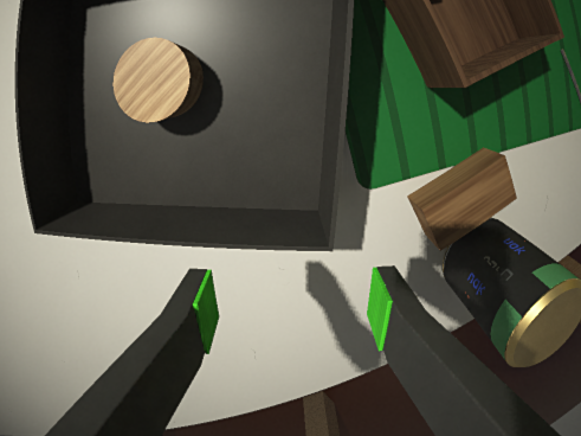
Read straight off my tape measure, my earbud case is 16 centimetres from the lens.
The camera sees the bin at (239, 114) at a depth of 19.4 centimetres.
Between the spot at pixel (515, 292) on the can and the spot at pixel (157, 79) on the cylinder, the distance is 24.7 centimetres.
